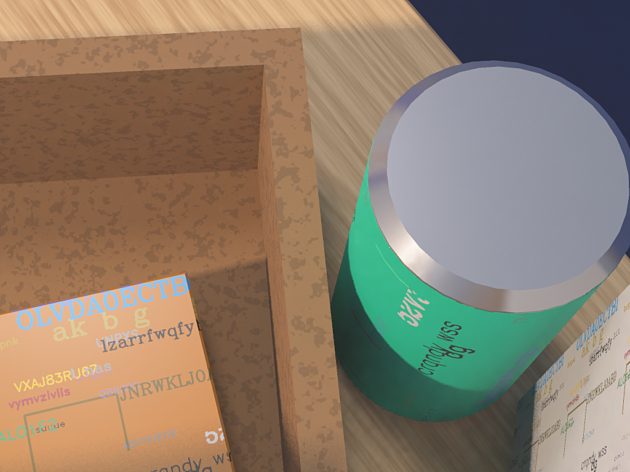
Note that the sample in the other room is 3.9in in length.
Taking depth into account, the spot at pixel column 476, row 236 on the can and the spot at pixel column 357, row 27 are 7in apart.
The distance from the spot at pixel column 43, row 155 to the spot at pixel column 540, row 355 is 6.9in.
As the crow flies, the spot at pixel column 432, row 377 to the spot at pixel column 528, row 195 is 2.9in.
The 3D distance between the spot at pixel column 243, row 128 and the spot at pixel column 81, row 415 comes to 4in.
